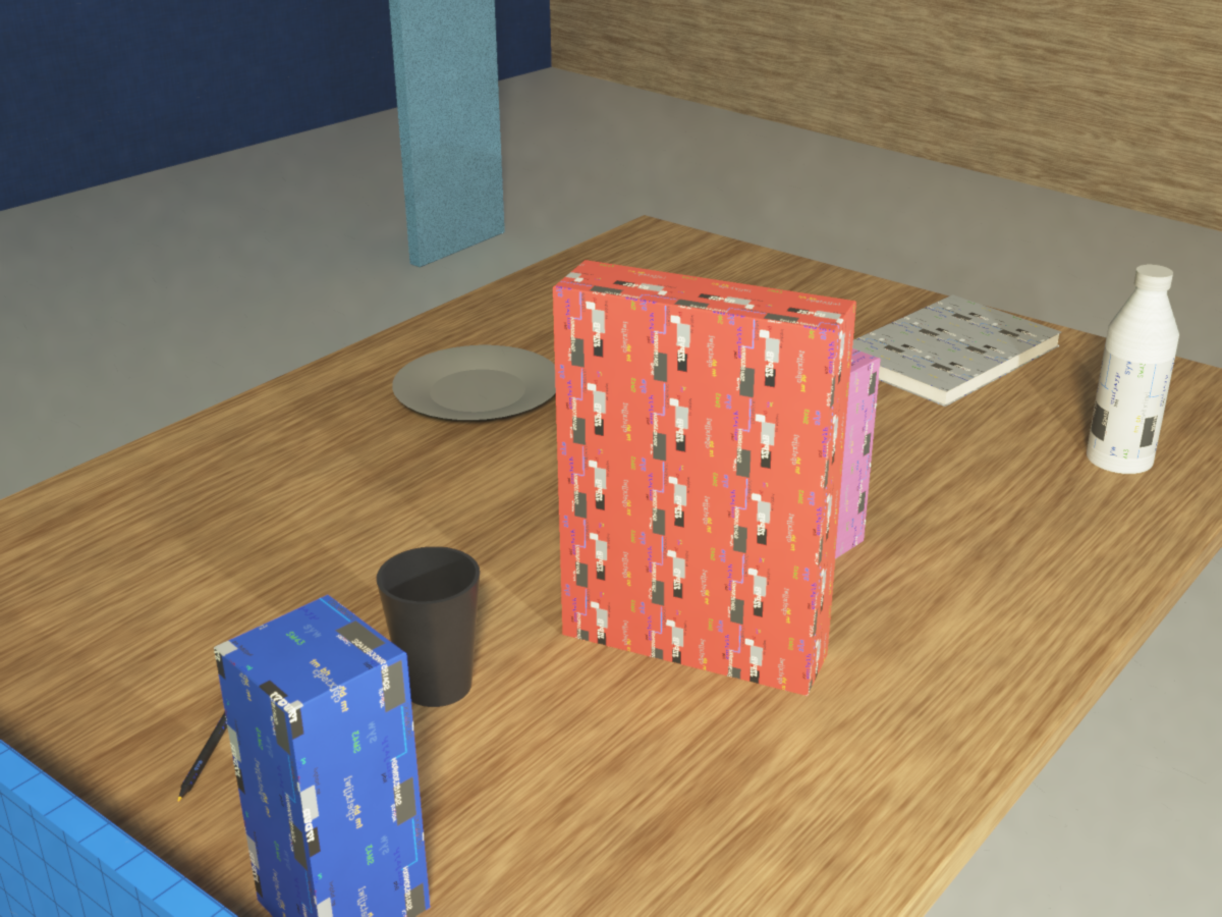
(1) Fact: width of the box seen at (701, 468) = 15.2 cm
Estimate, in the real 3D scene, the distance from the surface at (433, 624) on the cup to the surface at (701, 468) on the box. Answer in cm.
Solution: Approx. 16.1 cm.
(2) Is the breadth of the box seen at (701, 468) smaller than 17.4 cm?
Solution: Yes.
